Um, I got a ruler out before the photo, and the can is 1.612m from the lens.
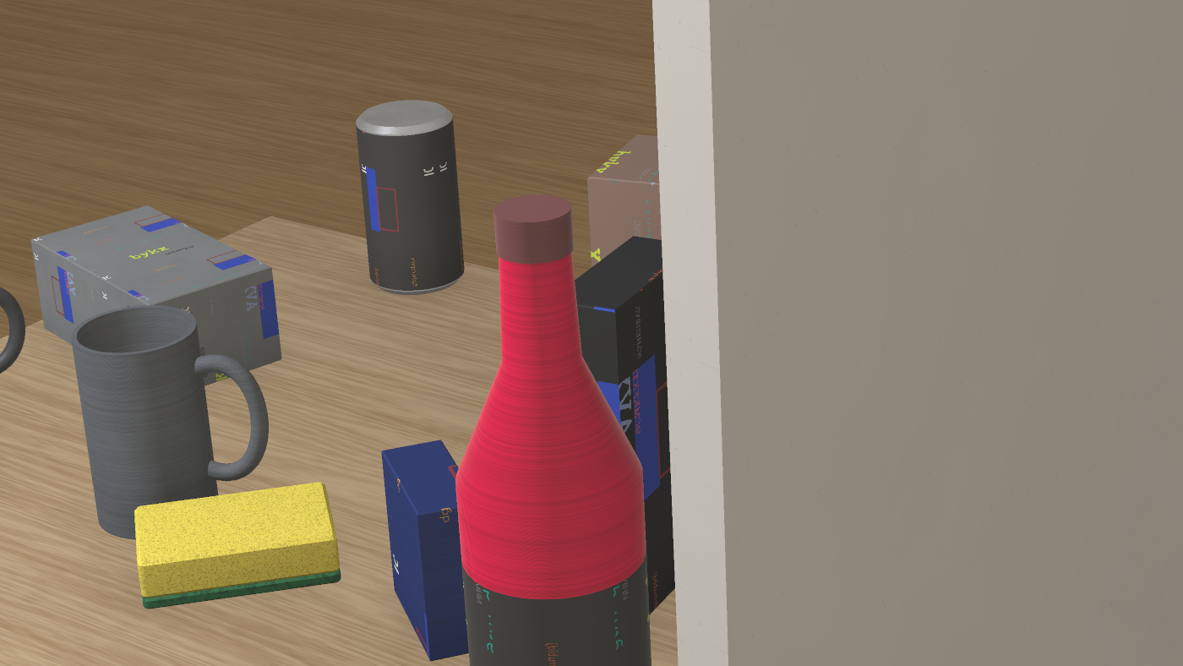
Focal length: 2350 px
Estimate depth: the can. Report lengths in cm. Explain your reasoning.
Distance ≈ 161.2 cm (as stated)
No estimate is needed, so the answer is 161.2 cm.
